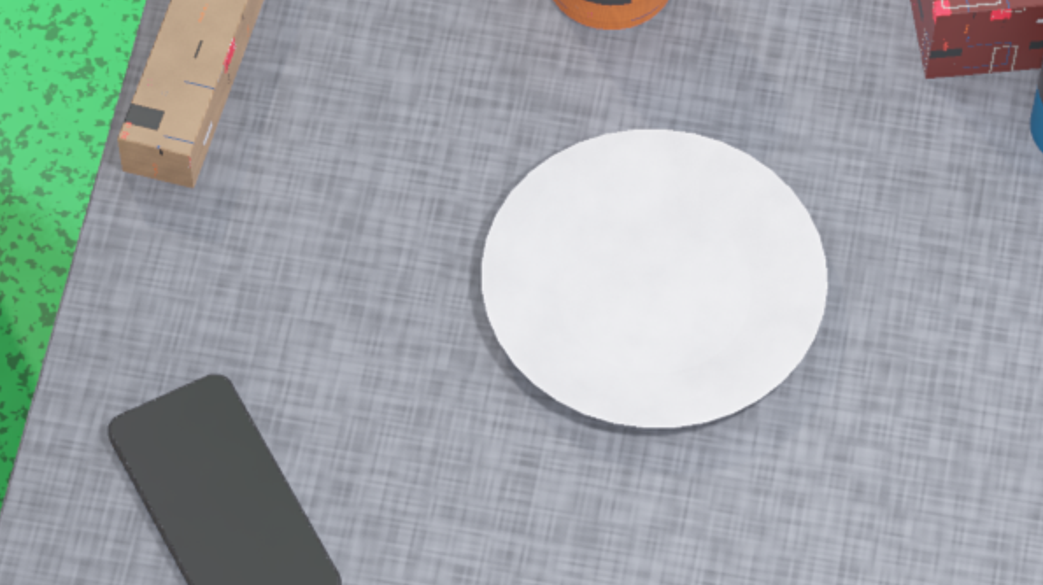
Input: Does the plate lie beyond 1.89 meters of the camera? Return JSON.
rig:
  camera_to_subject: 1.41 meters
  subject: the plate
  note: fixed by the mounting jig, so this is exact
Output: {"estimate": false}
